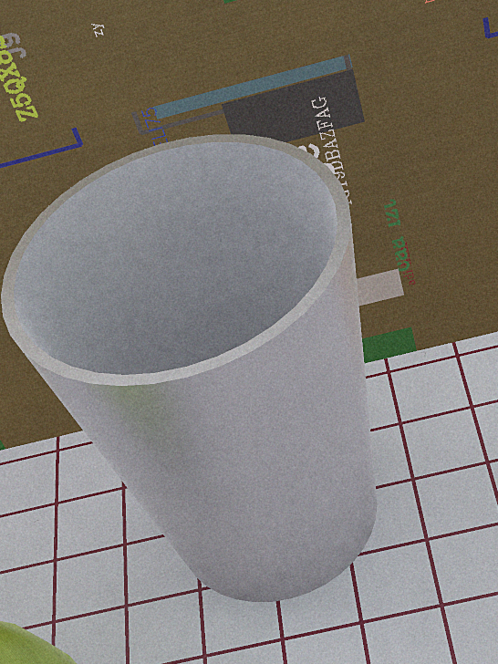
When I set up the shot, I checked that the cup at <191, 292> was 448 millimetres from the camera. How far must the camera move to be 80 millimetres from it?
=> 368 millimetres.
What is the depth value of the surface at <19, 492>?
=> 510 millimetres.
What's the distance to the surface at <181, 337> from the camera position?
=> 456 millimetres.
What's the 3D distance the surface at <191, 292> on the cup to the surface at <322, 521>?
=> 92 millimetres.
